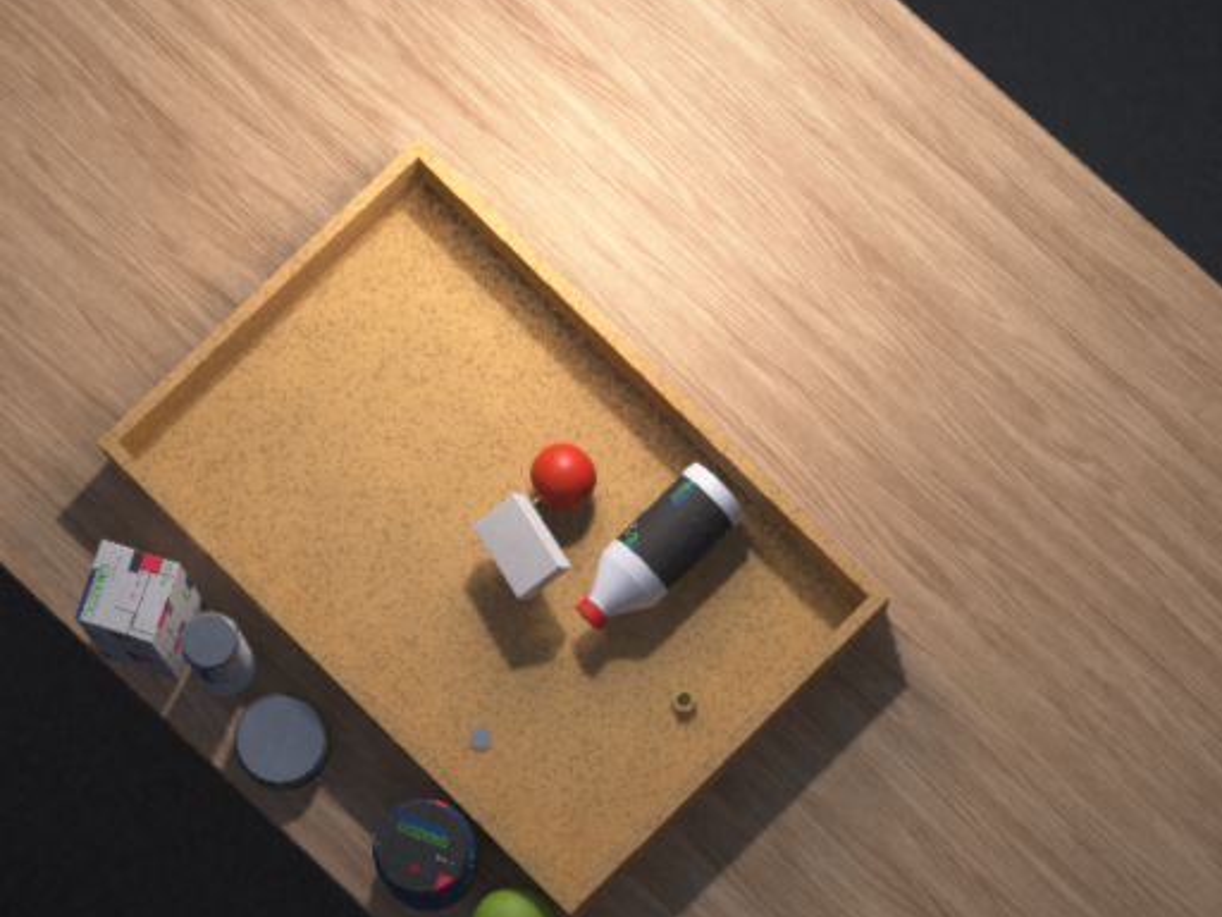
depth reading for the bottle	3.76 m
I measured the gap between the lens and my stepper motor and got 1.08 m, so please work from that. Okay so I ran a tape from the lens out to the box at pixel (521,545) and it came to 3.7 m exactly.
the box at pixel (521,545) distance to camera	3.7 m
